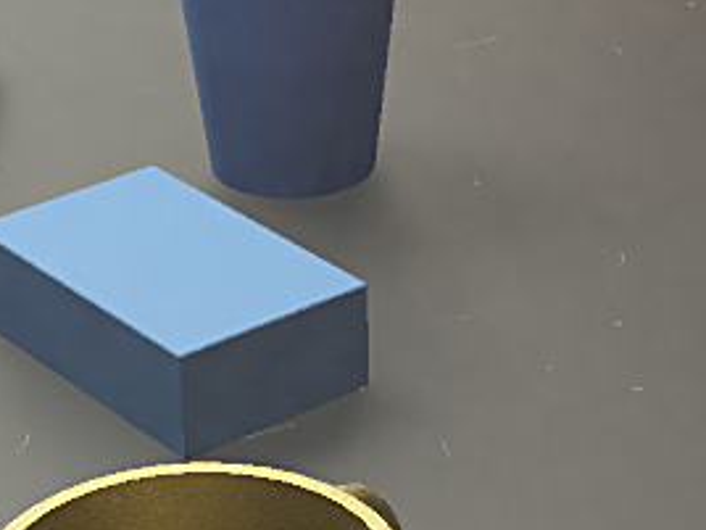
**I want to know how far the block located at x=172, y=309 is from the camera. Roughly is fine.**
27 in

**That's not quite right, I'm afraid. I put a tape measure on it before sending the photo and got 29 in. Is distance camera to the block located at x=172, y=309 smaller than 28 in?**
no

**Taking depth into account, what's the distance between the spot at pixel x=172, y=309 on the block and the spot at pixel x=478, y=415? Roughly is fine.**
3 in

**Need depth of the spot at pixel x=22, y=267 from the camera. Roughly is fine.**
30 in

